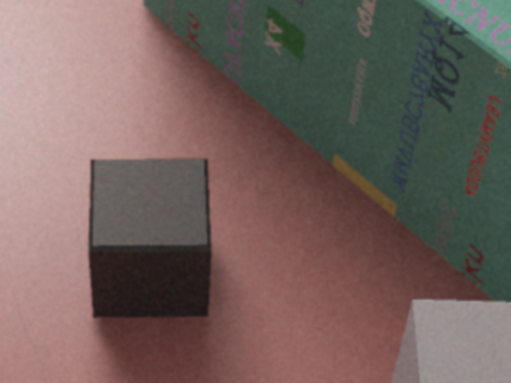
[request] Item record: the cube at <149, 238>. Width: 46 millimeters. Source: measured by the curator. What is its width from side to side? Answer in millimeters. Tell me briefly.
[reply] Edge to edge, the cube at <149, 238> spans 46 millimeters.
